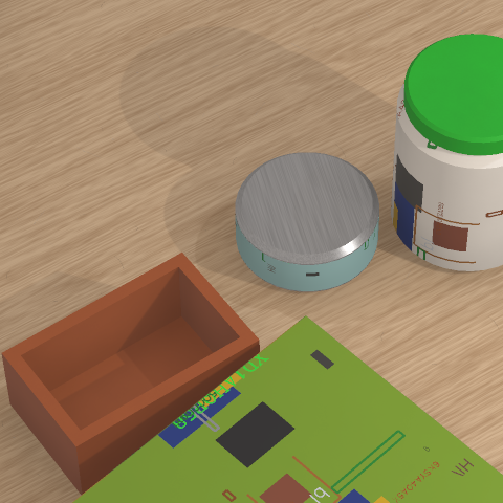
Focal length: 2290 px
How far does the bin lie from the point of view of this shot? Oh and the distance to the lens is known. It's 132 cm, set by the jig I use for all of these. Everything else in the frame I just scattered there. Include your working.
Depth ≈ 132.0 cm, as given
Answer: 132.0 cm
